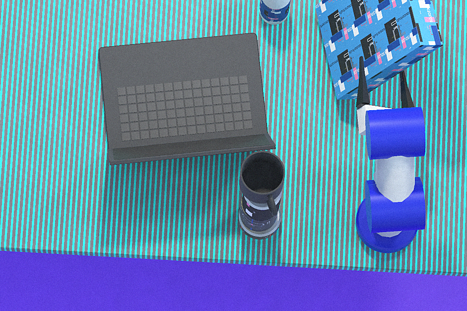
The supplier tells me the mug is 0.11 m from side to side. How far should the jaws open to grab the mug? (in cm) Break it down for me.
Real size ≈ 11.0 cm (as stated)
No estimate is needed, so the answer is 11.0 cm.
